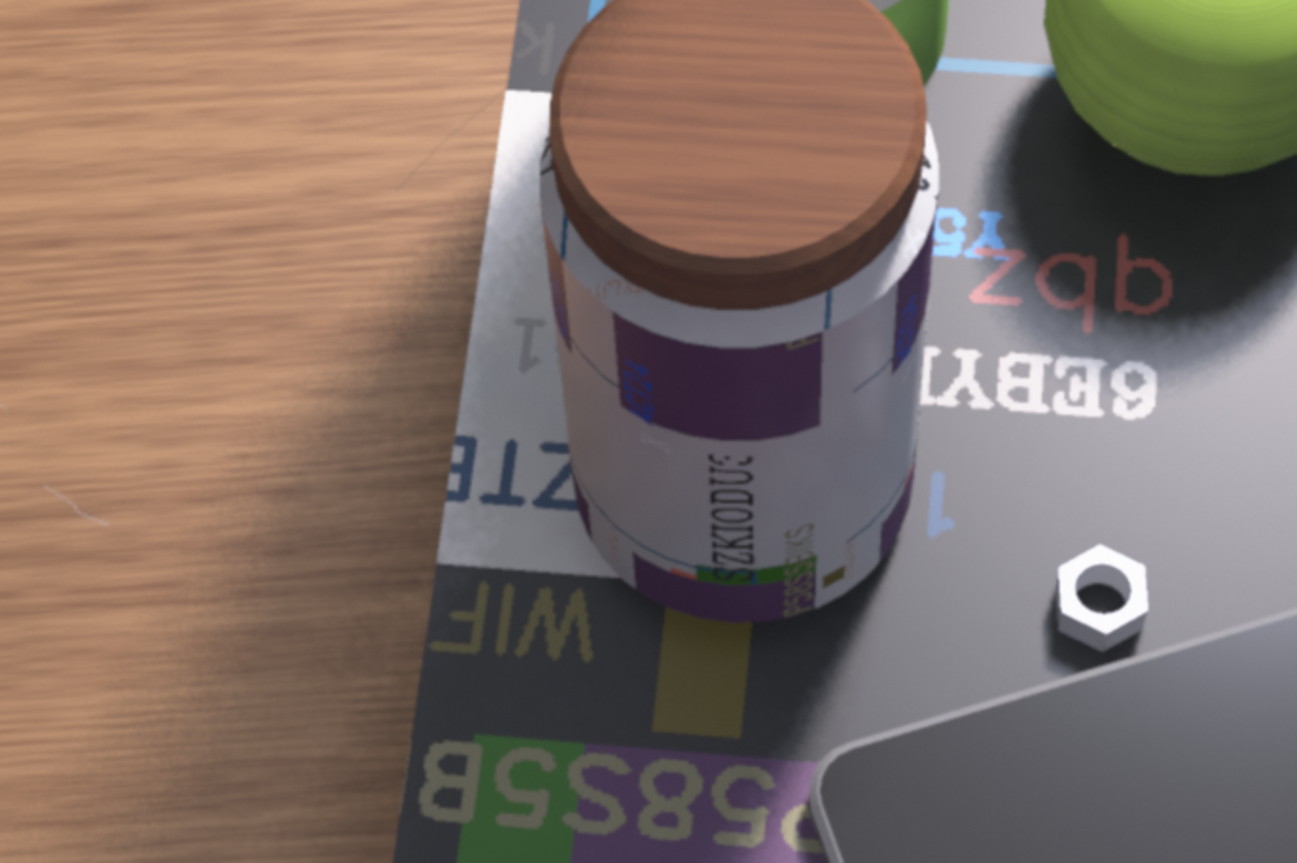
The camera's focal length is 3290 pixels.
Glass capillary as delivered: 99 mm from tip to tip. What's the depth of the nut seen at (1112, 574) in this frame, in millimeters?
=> 626
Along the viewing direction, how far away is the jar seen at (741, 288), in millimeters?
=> 519
